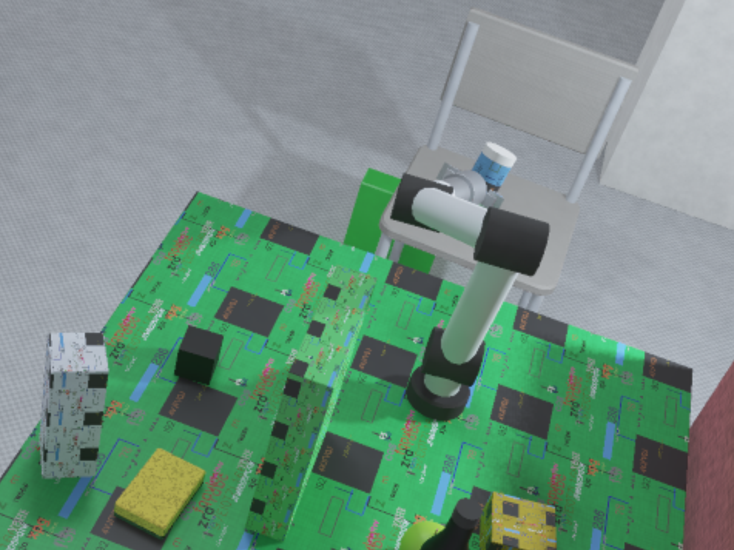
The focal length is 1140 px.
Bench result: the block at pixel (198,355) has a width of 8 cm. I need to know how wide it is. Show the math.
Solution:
Physical size ≈ 8.0 cm (given)
There's nothing to calculate: the width is 8.0 cm.
